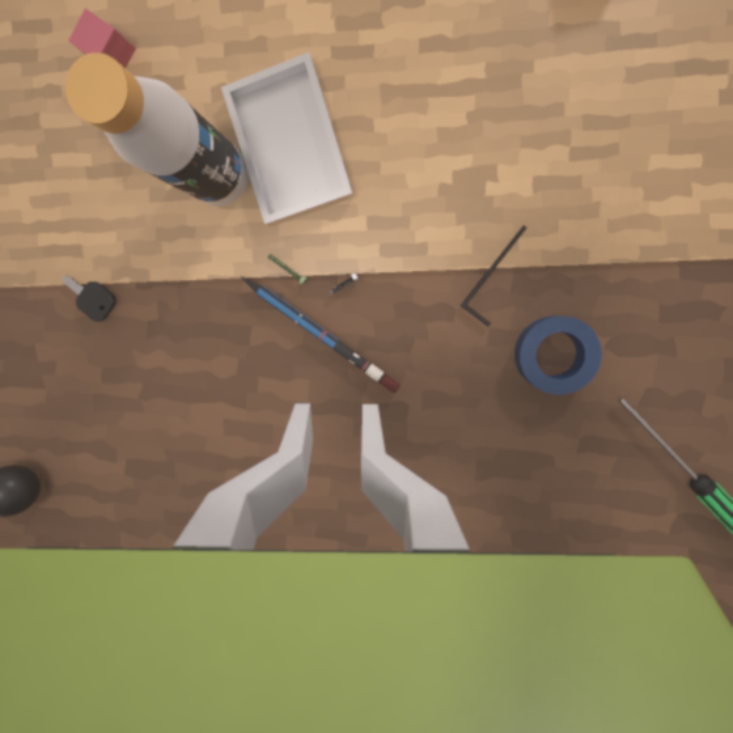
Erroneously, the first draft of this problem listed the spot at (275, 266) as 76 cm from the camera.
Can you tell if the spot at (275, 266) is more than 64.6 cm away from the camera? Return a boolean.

false

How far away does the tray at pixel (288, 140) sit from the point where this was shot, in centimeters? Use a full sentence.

The distance from the camera to the tray at pixel (288, 140) is 32.7 cm.

